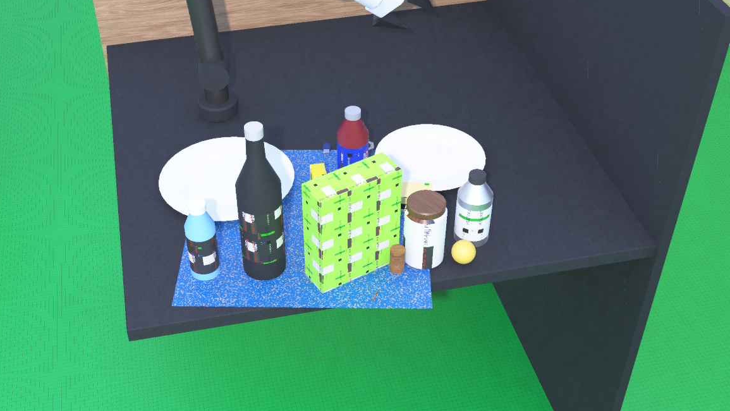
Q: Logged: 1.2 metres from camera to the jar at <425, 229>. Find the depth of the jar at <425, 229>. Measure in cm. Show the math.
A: Depth = 120.0 cm (given)
So the depth is 120.0 cm.
